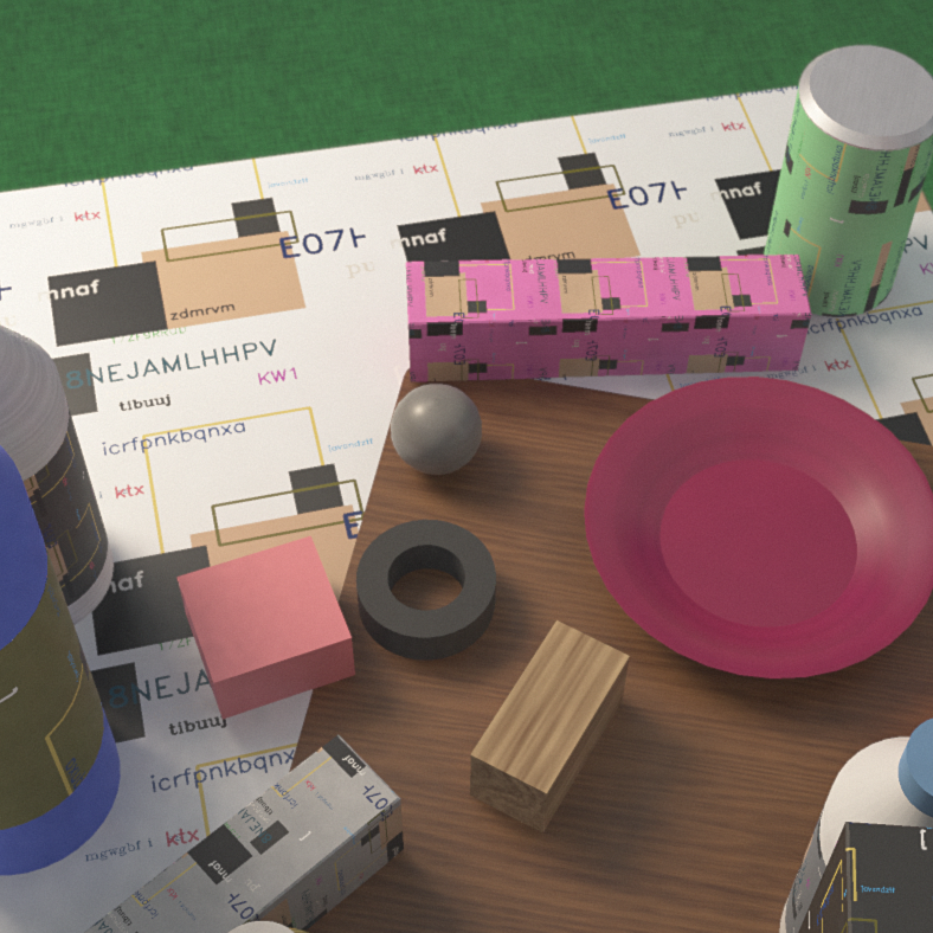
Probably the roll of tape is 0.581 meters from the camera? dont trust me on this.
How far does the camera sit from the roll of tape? 0.72 meters
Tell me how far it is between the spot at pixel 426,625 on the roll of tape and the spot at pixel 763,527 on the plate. 0.158 meters
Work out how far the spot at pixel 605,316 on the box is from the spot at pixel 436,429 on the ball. 0.095 meters
